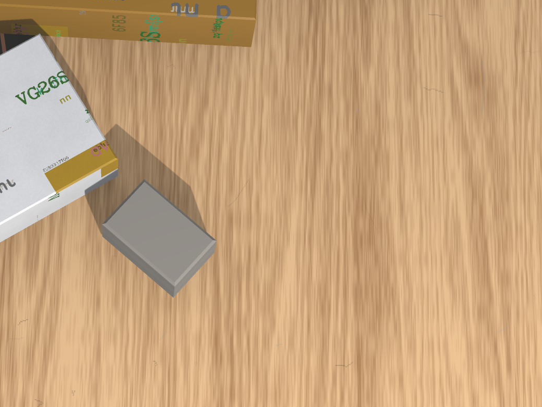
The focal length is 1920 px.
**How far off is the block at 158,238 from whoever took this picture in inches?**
33.5

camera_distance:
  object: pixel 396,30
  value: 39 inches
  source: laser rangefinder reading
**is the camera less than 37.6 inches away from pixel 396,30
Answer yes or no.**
no

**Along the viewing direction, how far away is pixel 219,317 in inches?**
37

